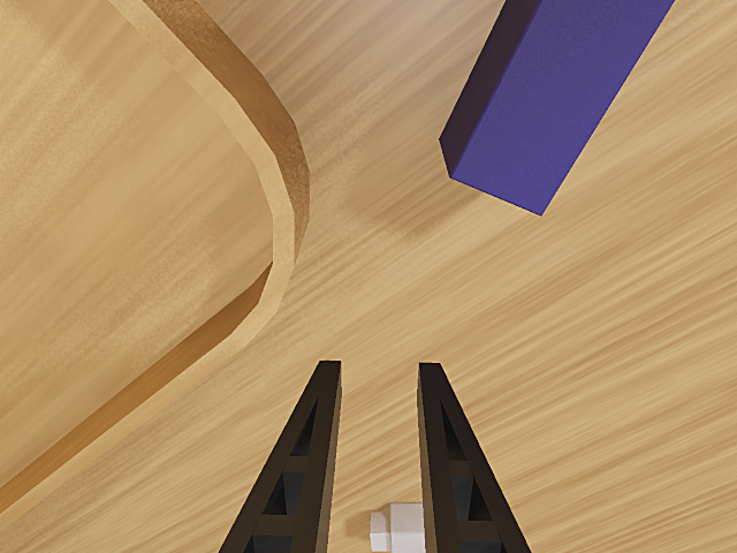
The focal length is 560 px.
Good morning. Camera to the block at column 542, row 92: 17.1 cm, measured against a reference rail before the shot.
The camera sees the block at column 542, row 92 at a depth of 17.1 cm.
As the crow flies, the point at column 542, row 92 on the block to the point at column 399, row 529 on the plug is 25.1 cm.
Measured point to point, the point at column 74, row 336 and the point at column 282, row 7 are 18.8 cm apart.
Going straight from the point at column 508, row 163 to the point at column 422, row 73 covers 5.9 cm.
